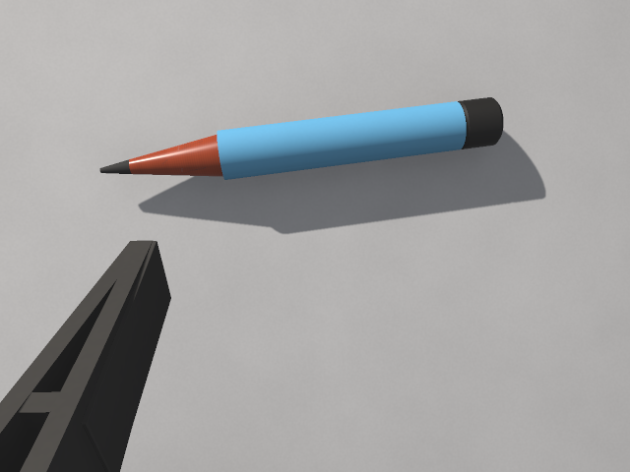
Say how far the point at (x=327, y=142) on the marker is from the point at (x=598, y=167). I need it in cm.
8.5 cm
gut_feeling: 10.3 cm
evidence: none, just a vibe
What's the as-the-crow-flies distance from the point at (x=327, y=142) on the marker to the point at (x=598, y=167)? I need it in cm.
8.5 cm
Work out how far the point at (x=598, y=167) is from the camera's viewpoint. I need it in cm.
15.6 cm
